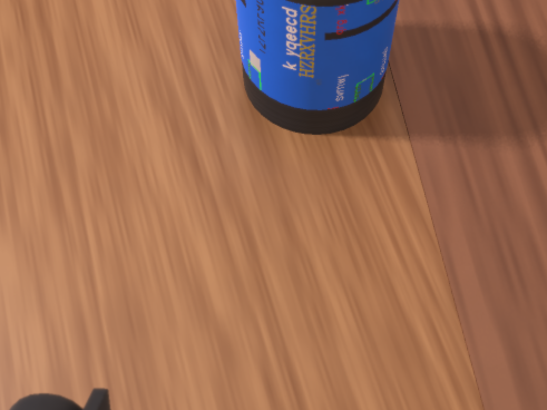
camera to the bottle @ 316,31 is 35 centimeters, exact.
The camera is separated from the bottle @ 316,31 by 35 centimeters.
